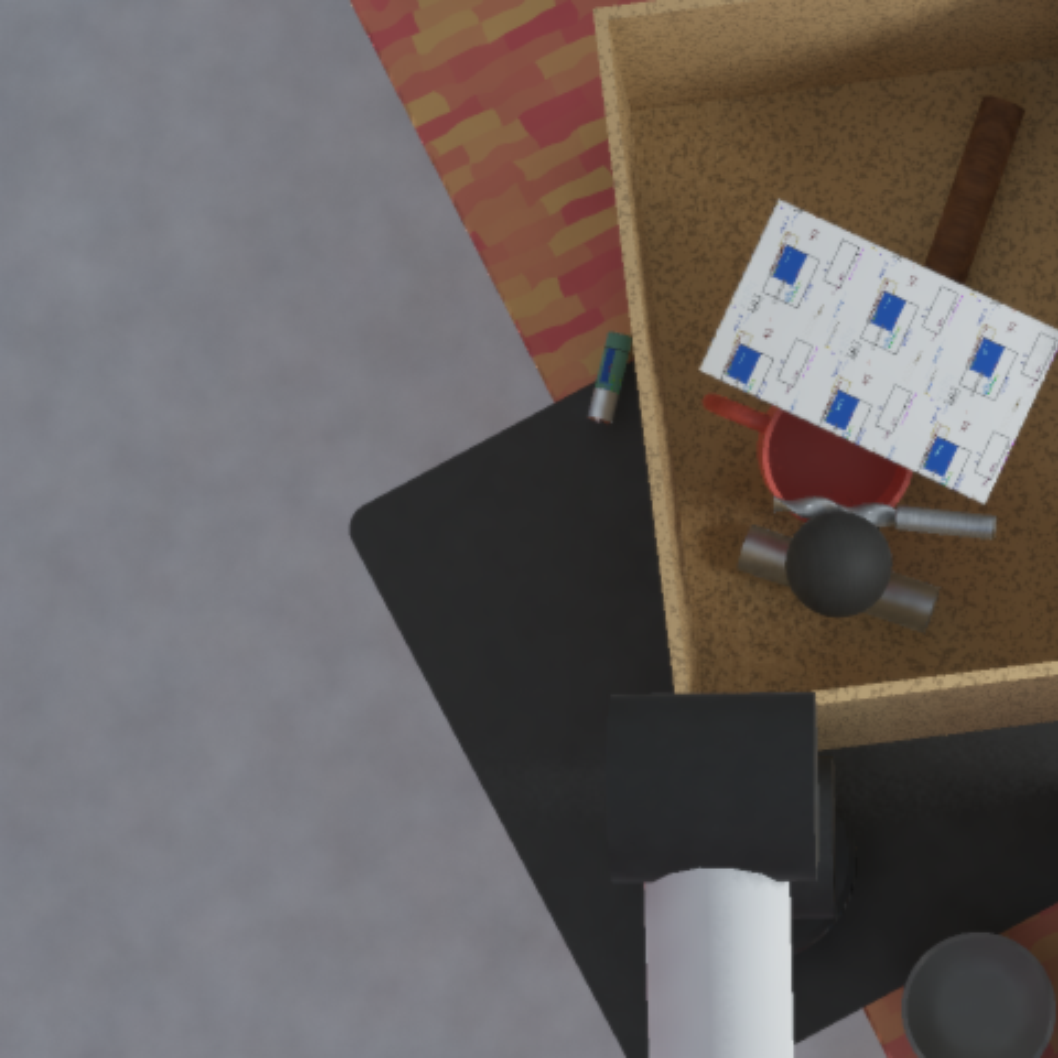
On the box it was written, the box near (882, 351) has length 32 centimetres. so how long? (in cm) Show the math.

Real size = 32.0 cm (given)
There's nothing to calculate: the length is 32.0 cm.
